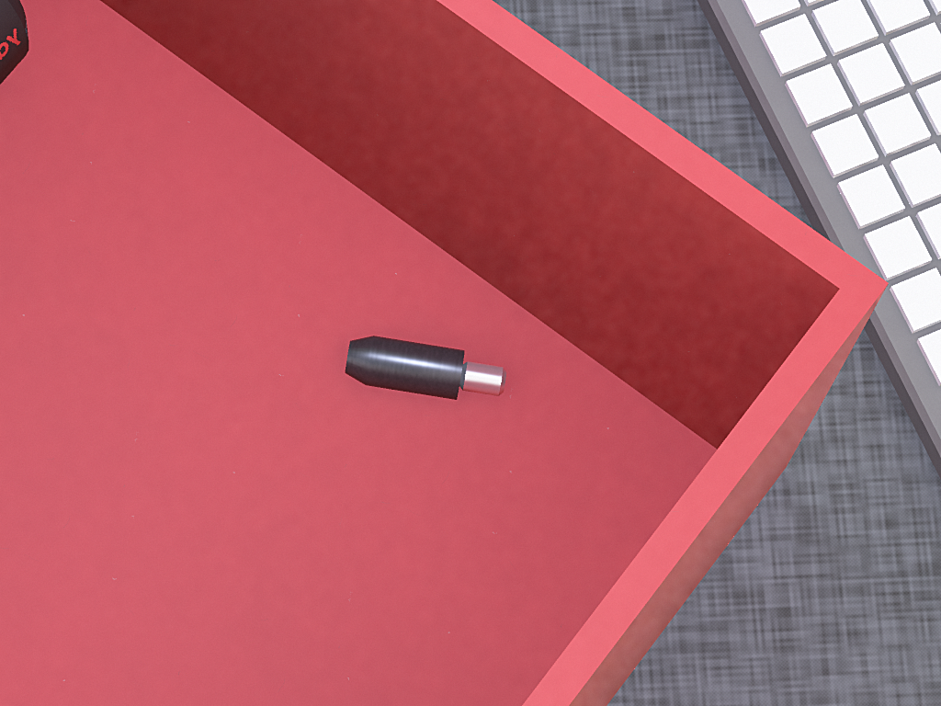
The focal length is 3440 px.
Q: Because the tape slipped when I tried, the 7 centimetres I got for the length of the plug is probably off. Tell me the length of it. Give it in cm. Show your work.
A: Depth ≈ 106.5 cm
Endpoints: (348, 357), (505, 382)
Apparent span = sqrt((505 - 348)^2 + (382 - 357)^2) = 159 px
Actual span = depth * apparent span / focal length = 106.5 * 159 / 3440 = 4.9 cm
